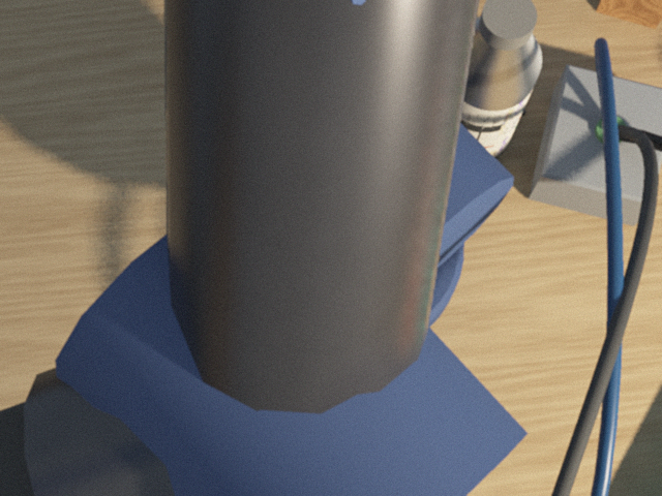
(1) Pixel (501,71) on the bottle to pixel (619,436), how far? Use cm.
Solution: 24.7 cm
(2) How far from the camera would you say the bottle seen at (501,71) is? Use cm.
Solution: 61 cm
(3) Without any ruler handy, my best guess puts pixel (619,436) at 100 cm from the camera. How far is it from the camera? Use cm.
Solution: 68.2 cm
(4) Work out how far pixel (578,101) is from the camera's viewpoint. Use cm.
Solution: 69.9 cm
